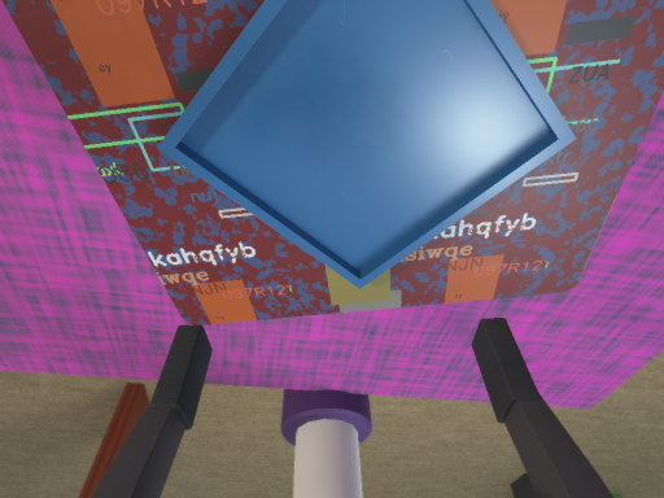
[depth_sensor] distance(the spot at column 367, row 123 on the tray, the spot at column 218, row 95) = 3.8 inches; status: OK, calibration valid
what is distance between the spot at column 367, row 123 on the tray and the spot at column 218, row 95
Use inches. 3.8 inches
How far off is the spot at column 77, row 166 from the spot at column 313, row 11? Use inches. 7.8 inches
